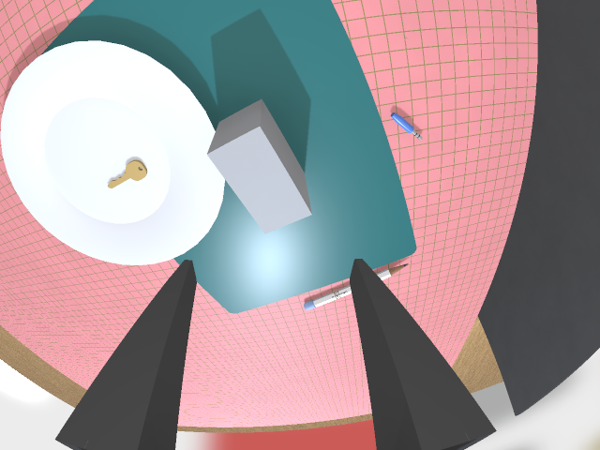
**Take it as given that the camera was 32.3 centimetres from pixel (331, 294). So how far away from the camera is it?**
32.3 centimetres

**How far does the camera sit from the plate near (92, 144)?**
19.3 centimetres

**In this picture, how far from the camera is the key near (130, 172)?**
21 centimetres

